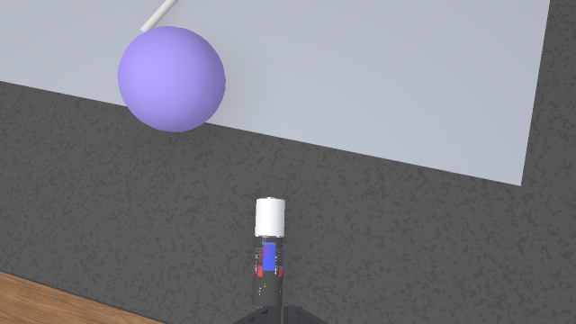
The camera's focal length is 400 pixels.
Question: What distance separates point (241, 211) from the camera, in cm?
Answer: I'd estimate 27.2cm.

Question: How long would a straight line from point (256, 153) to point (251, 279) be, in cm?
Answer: I'd say 8.4cm.

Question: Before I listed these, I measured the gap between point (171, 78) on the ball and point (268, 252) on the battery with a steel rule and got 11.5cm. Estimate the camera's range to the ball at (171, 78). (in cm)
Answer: That's 22.7cm.

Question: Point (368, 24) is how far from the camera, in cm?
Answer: Depth: 27.7cm.

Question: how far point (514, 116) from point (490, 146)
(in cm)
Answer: Straight line: 2.4cm.

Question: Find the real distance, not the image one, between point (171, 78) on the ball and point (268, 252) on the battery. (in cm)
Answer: From what you told me, 11.5cm.

